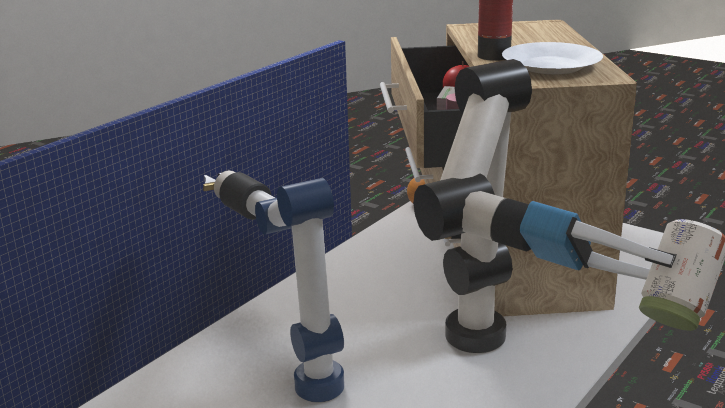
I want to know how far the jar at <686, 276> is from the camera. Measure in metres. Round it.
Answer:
1.08
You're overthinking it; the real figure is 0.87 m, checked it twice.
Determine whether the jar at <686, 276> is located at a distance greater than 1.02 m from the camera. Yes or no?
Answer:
no
